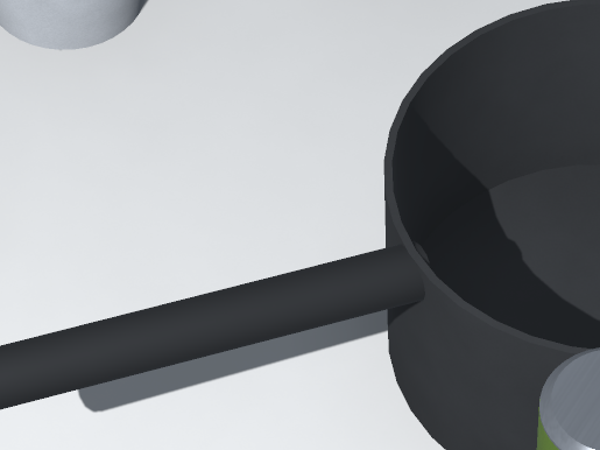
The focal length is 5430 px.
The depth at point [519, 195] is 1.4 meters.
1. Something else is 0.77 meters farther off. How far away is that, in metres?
That comes to 2.17 meters.
